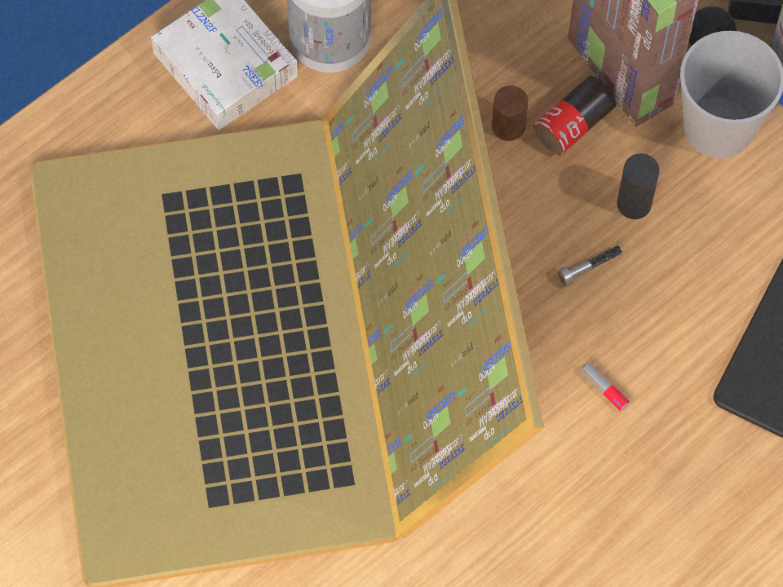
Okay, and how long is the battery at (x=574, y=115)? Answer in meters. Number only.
0.07
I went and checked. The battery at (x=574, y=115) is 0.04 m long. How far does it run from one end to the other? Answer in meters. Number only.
0.04
